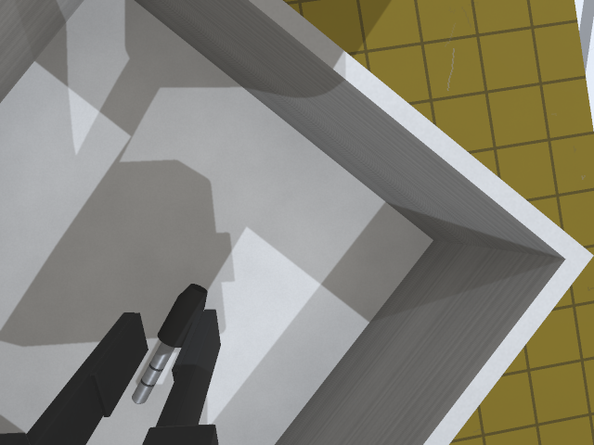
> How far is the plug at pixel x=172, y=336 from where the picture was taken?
0.134 m
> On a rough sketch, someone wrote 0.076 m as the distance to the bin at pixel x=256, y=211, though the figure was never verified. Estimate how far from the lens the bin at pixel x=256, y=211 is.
0.147 m
